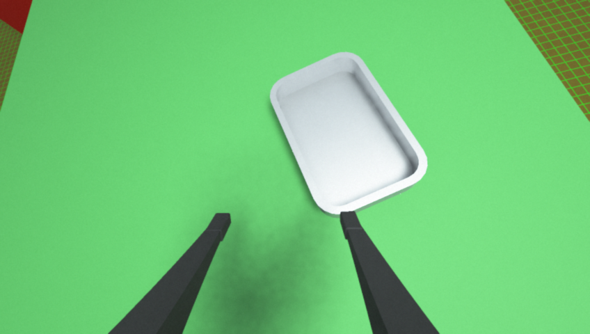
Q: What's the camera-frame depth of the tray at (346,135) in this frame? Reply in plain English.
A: The z-distance from the camera to the tray at (346,135) is 0.27 m.
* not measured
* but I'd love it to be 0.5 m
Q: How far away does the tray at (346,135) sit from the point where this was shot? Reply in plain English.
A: The tray at (346,135) has a depth from the camera of 0.27 m.
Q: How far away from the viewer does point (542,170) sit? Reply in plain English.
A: Point (542,170) has a depth from the camera of 0.228 m.
